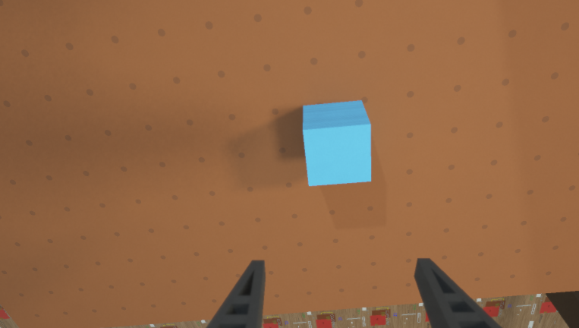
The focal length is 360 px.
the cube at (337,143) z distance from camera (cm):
23.1
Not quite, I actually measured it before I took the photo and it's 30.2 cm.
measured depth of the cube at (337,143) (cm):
30.2
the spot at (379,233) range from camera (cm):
42.1
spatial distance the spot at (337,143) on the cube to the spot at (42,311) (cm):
49.5
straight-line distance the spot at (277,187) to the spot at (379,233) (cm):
13.4
